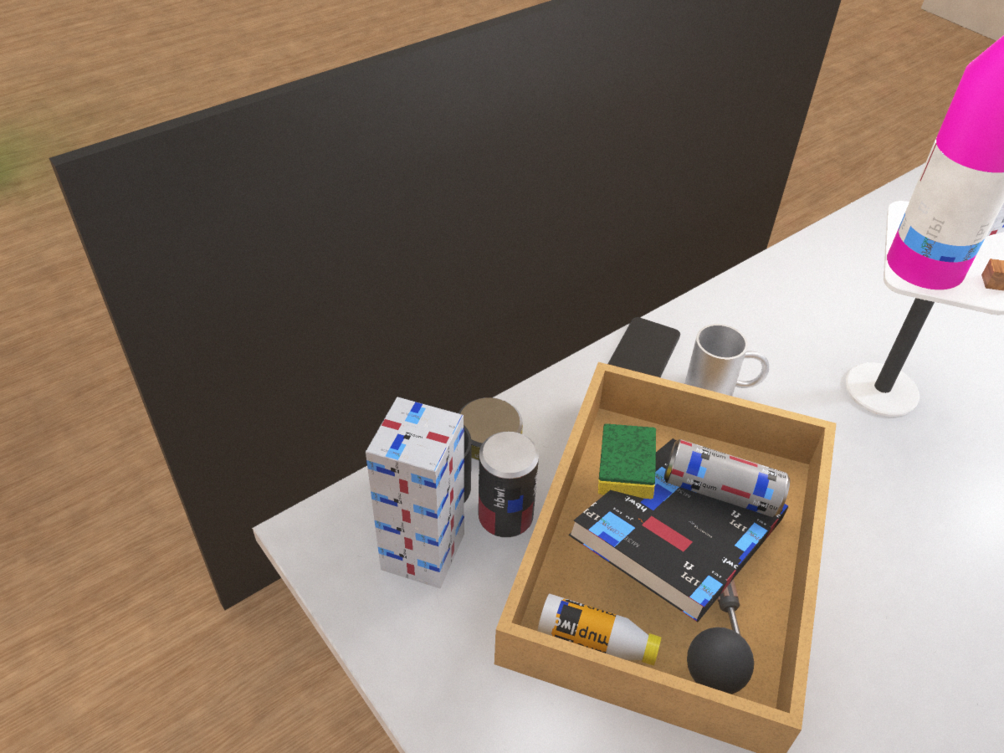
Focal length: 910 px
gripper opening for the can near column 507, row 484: 0.06 metres
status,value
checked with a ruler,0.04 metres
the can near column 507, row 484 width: 0.04 metres
